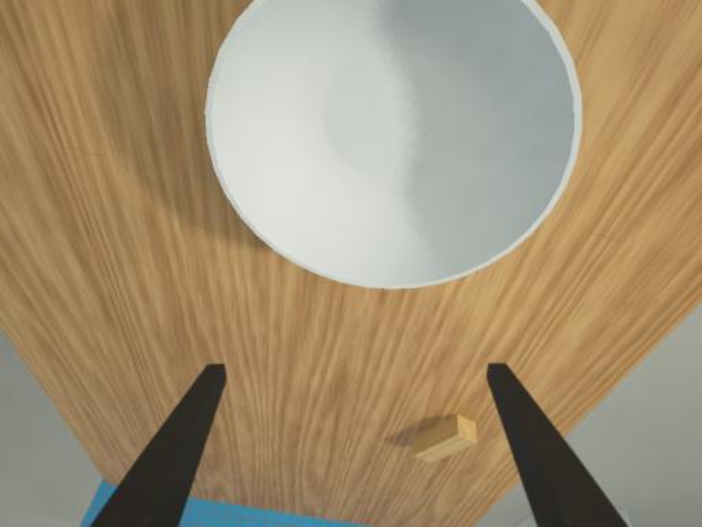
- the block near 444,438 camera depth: 460 mm
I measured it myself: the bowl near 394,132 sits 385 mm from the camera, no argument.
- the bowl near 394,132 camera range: 385 mm
